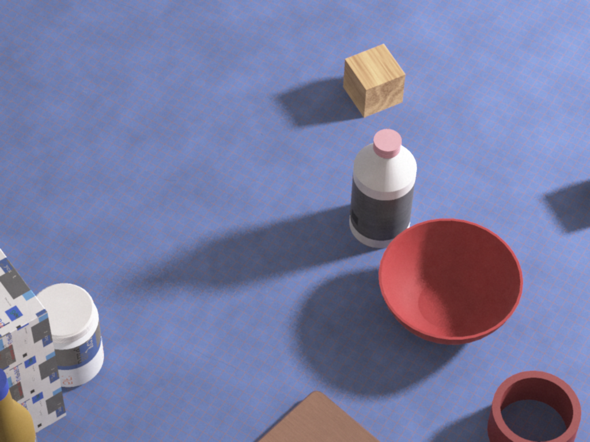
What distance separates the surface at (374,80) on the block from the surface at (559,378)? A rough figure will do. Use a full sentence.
Between the surface at (374,80) on the block and the surface at (559,378), the distance is 0.4 meters.
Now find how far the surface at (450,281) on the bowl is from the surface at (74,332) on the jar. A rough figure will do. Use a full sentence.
The surface at (74,332) on the jar and the surface at (450,281) on the bowl are 0.4 meters apart.
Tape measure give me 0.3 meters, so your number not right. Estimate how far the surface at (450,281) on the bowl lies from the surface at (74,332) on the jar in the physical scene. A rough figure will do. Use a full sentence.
The straight-line distance between the surface at (74,332) on the jar and the surface at (450,281) on the bowl is 0.3 meters.
